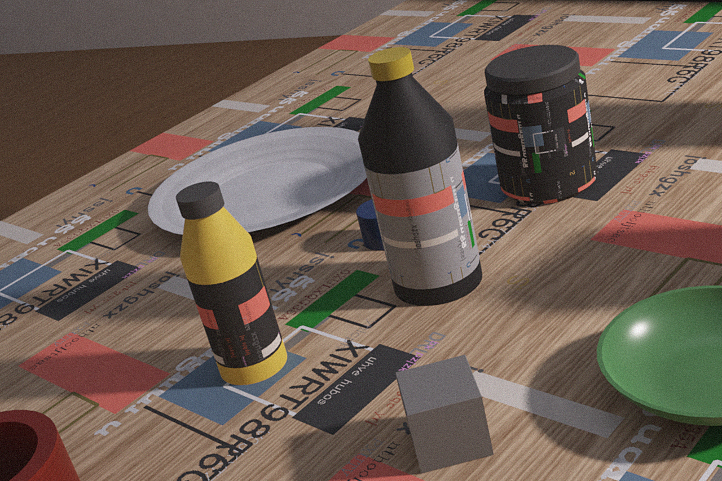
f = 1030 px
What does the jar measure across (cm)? roughly 8.2 cm
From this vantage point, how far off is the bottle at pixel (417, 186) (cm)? roughly 72.1 cm
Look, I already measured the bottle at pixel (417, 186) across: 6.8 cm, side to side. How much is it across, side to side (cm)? 6.8 cm
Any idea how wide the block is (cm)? roughly 4.4 cm
